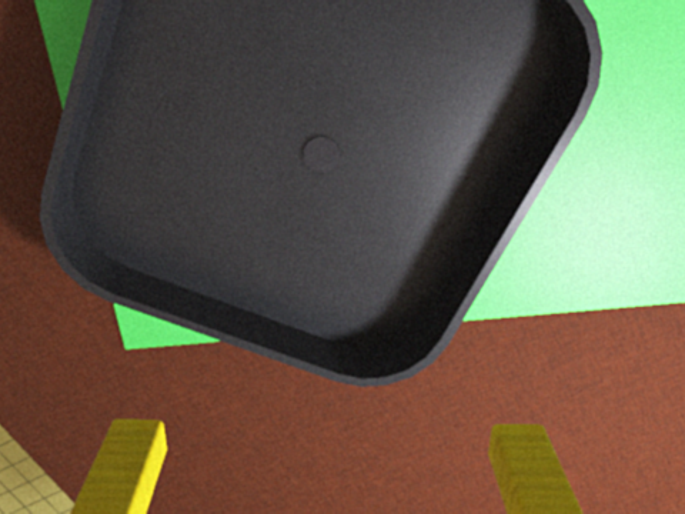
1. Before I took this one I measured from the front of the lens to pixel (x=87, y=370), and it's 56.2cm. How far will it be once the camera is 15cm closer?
41.2cm
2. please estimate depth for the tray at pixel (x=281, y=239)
51cm
